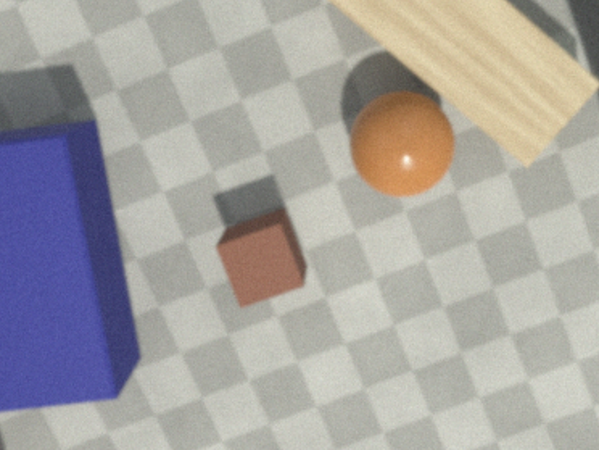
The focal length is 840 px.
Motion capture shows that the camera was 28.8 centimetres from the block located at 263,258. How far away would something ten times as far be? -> That comes to 288 centimetres.
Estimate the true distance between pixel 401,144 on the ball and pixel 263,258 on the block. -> I get 6.3 centimetres.
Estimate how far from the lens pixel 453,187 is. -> The depth is 30.2 centimetres.
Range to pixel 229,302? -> Depth: 31.8 centimetres.
